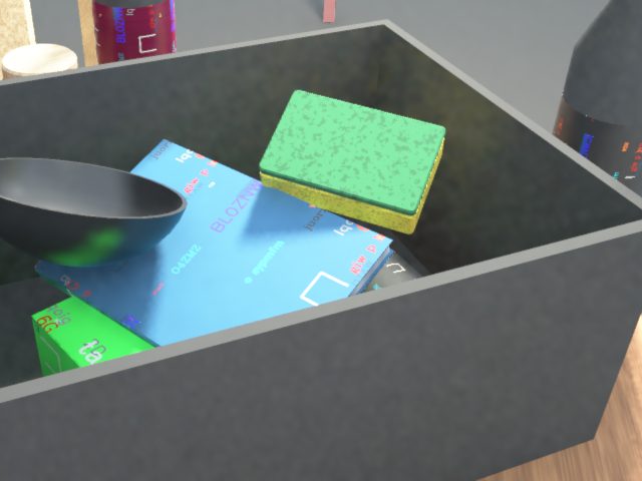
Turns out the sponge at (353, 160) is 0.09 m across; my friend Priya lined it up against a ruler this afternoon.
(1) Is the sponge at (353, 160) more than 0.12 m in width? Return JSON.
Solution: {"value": false}
